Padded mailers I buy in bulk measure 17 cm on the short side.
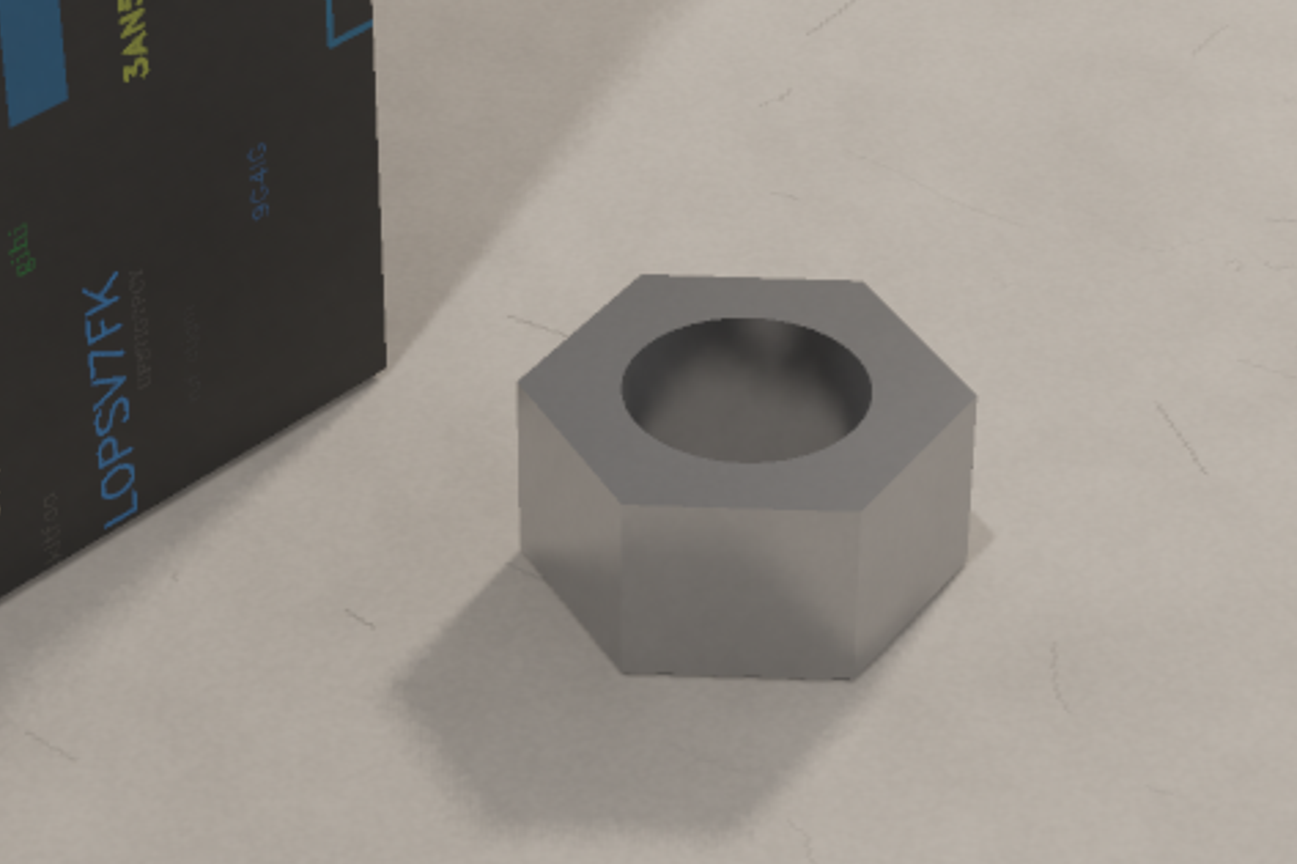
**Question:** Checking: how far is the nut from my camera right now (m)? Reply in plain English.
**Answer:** The depth is 0.331 m.

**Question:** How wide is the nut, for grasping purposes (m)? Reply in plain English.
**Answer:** My estimate is 0.036 m.

